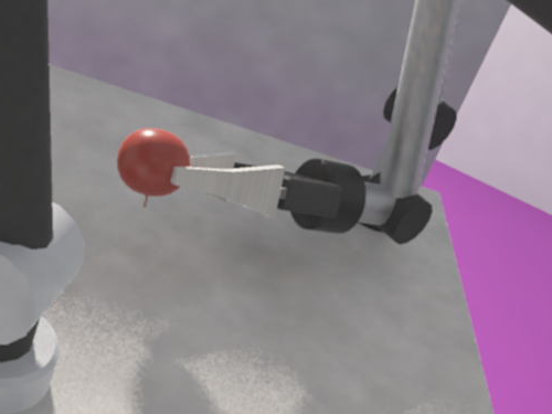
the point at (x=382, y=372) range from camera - 885mm
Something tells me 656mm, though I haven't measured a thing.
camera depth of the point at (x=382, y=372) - 885mm
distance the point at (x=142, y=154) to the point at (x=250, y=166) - 140mm
